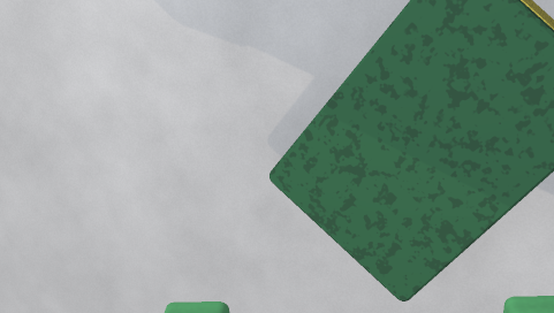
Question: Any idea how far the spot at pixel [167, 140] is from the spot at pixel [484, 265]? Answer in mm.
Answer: Roughly 149 mm.

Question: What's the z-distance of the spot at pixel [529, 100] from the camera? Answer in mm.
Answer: It's about 200 mm away.

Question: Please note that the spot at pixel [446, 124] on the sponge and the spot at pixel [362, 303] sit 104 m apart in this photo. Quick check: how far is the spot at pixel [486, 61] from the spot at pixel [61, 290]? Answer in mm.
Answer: roughly 265 mm

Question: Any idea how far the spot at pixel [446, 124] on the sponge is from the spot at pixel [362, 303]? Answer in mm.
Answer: About 104 mm, going by the photo. Is 104 m a typo?

